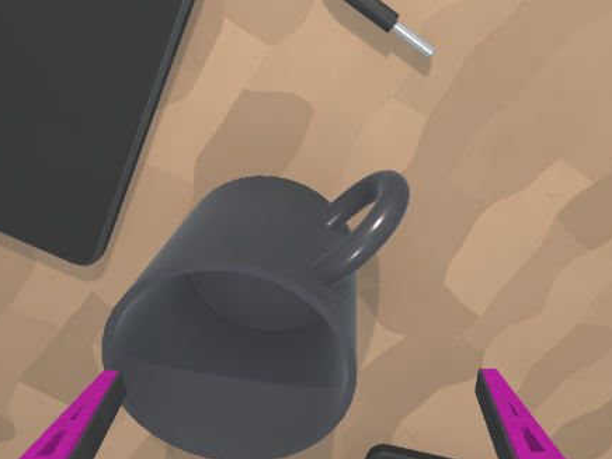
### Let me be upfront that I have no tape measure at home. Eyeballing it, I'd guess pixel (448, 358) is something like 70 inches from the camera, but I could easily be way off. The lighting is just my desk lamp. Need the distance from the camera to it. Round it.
about 9 inches

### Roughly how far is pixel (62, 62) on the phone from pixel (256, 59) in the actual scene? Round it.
about 3 inches

